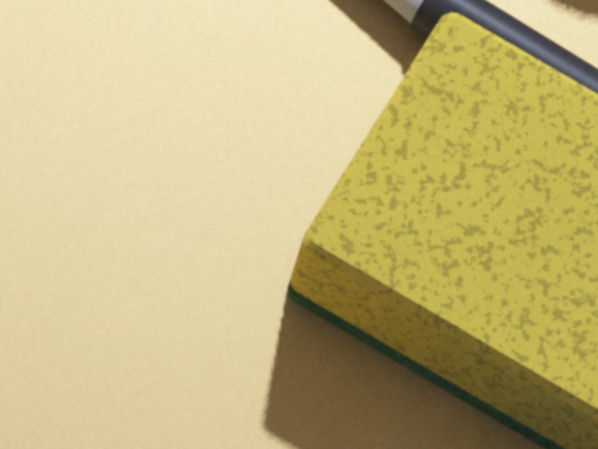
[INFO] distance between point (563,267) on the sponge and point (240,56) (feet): 0.4
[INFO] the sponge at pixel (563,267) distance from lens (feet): 4.9
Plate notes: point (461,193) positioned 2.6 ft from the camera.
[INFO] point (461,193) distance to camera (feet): 2.6
